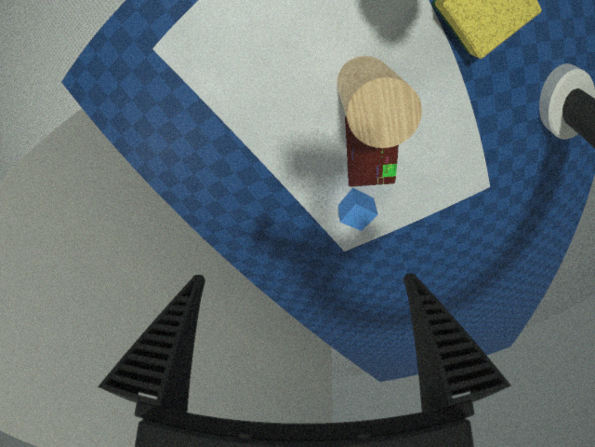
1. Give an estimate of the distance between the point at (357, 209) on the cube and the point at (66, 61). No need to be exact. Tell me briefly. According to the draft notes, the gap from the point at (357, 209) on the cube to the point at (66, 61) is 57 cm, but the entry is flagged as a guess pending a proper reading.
About 146 cm, straight-line.
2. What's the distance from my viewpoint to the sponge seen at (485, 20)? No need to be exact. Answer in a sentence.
It's 14 cm away.
